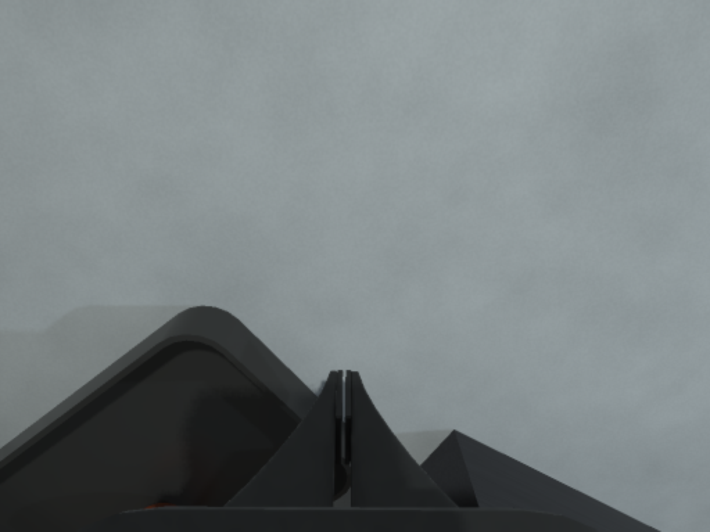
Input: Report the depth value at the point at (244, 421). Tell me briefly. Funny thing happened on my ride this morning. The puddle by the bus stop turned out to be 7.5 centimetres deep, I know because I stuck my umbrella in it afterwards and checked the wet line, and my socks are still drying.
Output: Along the camera's viewing axis, the point at (244, 421) is 15.4 centimetres out.
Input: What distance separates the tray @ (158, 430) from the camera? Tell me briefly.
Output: The camera sees the tray @ (158, 430) at a depth of 15.4 centimetres.
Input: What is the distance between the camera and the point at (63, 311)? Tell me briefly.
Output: The range from the camera to the point at (63, 311) is 13.7 centimetres.
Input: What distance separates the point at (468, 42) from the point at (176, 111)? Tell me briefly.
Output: The Euclidean distance from the point at (468, 42) to the point at (176, 111) measures 7.7 centimetres.
